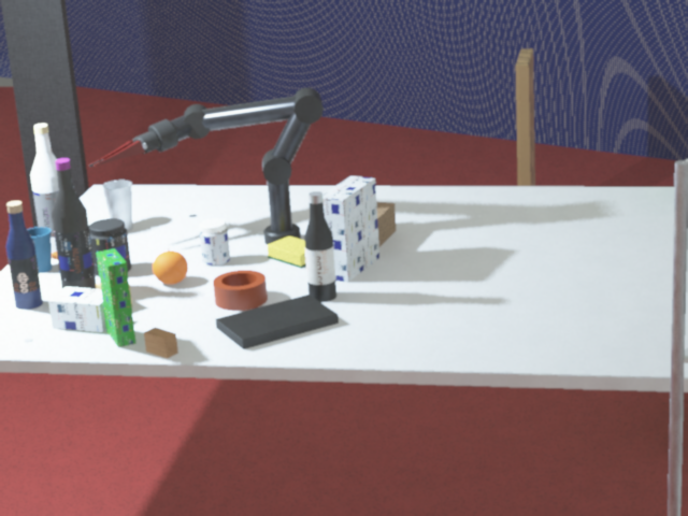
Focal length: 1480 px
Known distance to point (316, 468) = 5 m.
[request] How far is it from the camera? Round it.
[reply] The camera sees point (316, 468) at a depth of 5 m.
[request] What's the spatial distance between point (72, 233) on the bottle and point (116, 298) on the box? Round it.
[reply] As the crow flies, point (72, 233) on the bottle to point (116, 298) on the box is 0.4 m.
